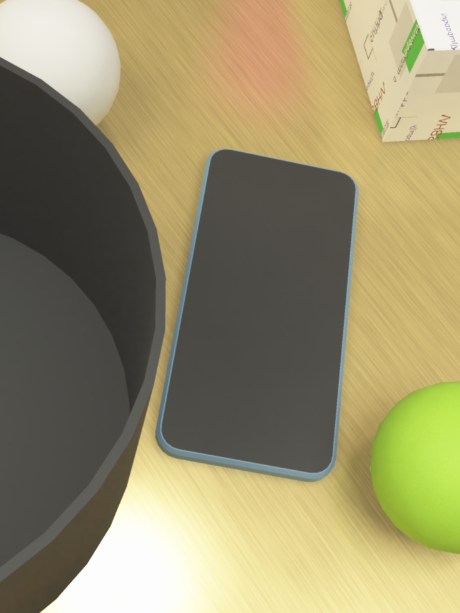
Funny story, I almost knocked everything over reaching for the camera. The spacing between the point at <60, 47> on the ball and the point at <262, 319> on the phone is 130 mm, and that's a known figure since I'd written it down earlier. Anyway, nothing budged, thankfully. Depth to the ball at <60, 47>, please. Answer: 333 mm
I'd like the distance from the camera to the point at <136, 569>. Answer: 307 mm
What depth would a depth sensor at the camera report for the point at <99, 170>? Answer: 271 mm
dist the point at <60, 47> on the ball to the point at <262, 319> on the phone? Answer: 130 mm
